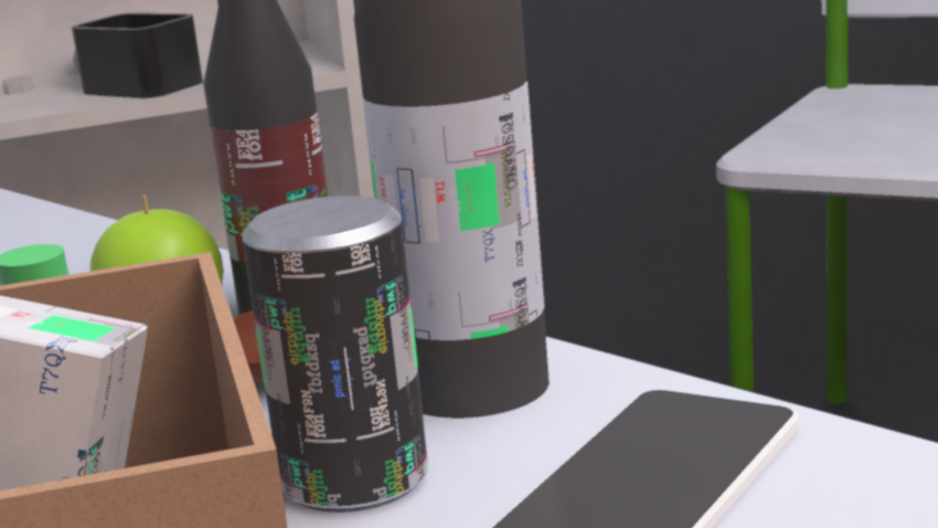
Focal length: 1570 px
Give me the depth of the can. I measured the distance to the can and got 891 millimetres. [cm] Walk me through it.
Depth ~ 89.1 cm (from the question)
No estimate is needed, so the answer is 89.1 cm.
